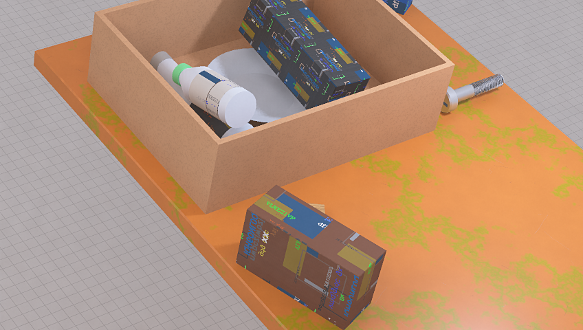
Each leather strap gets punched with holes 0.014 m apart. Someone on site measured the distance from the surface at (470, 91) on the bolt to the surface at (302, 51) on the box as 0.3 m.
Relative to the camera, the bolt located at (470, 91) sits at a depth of 2.4 m.
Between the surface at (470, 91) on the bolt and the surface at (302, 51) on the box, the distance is 0.3 m.
